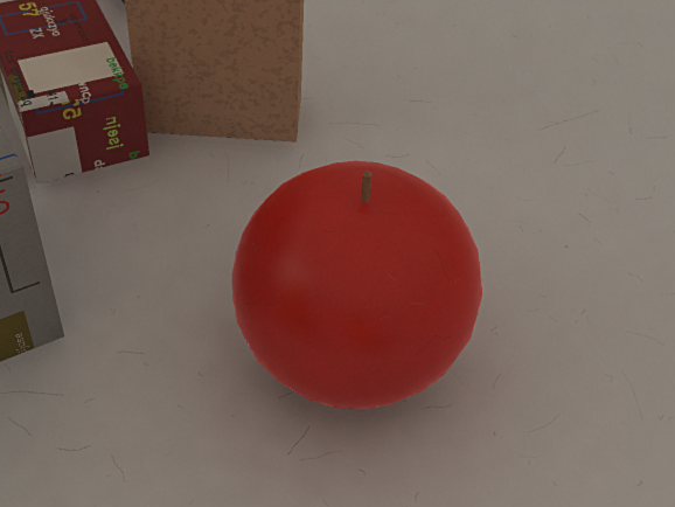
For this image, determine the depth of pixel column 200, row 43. Approximately 374 millimetres
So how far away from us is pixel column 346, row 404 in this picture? Approximately 291 millimetres
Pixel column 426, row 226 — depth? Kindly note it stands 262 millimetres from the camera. 262 millimetres
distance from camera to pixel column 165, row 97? Approximately 368 millimetres
